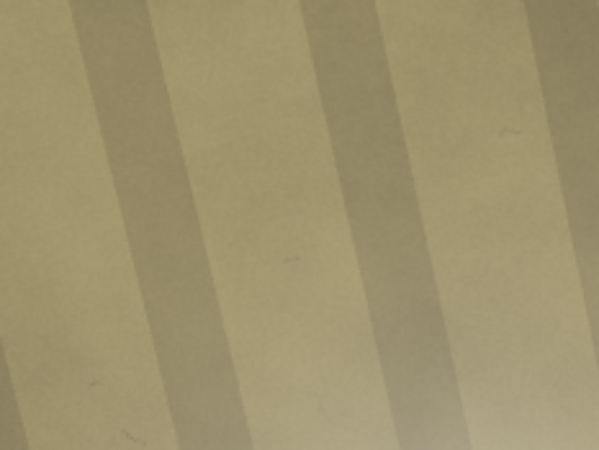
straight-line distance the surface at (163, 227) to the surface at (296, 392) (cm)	4
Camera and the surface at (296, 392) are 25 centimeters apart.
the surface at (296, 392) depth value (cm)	25
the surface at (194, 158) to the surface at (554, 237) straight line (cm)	7
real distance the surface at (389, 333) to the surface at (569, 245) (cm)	4
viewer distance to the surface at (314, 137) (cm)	25
